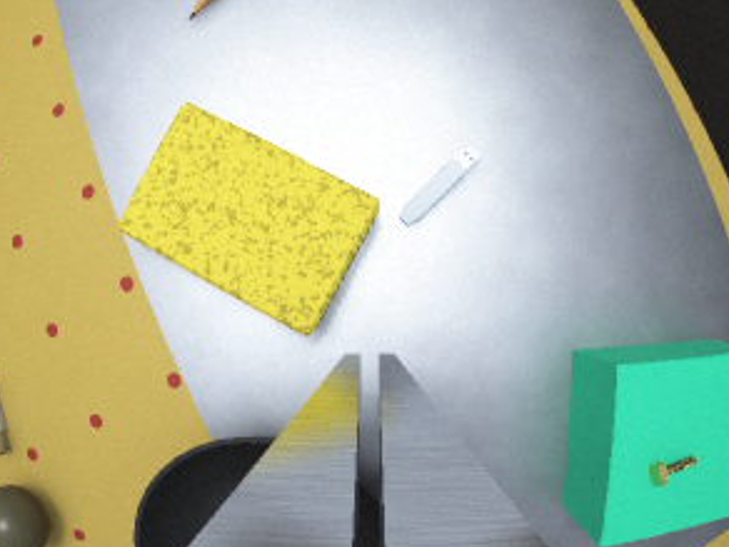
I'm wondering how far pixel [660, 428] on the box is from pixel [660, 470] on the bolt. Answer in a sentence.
Measured point to point, pixel [660, 470] on the bolt and pixel [660, 428] on the box are 2.1 centimetres apart.
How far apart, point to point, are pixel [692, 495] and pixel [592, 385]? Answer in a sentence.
Measured in 3D, the distance from pixel [692, 495] to pixel [592, 385] is 8.3 centimetres.
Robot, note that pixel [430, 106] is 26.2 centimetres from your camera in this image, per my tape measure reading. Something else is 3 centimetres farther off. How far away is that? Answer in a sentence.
It works out to 29.2 centimetres.
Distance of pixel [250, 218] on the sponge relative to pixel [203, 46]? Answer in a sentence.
Going straight from pixel [250, 218] on the sponge to pixel [203, 46] covers 11.5 centimetres.
